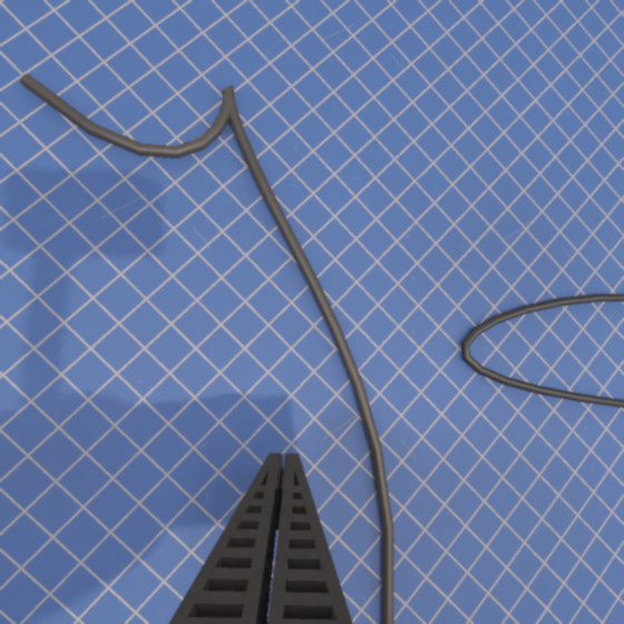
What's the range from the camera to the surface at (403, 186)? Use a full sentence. Measured from the camera, the surface at (403, 186) is 10.4 in away.
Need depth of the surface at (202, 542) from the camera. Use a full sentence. The z-distance from the camera to the surface at (202, 542) is 8.7 in.
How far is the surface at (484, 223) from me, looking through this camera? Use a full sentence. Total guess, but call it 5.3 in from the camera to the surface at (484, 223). The depth of the surface at (484, 223) is 10.8 in.
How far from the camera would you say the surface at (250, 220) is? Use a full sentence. The camera is separated from the surface at (250, 220) by 9.6 in.
